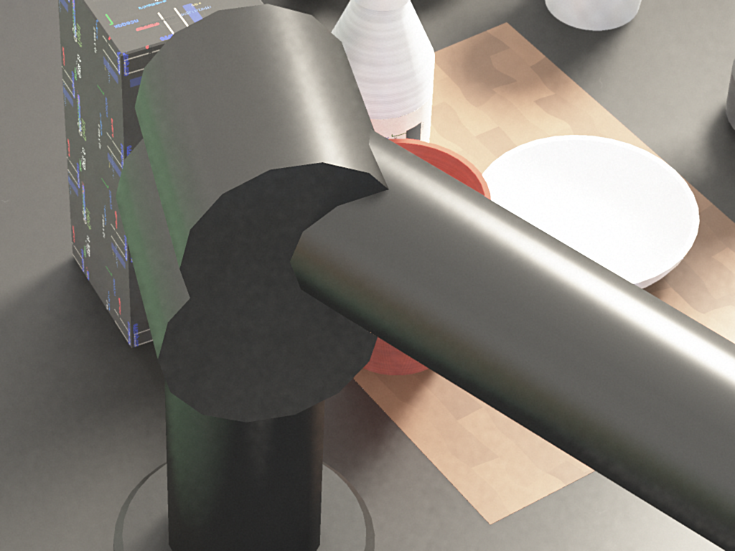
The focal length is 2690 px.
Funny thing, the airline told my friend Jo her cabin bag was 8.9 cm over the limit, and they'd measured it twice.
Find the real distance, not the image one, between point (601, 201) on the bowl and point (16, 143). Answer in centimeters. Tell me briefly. About 30.8 cm.
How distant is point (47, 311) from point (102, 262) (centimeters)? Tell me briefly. I get 4.1 cm.
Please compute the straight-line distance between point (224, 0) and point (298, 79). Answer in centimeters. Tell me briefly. My estimate is 21.1 cm.
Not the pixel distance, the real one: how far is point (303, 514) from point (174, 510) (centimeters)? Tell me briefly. Close to 5.6 cm.
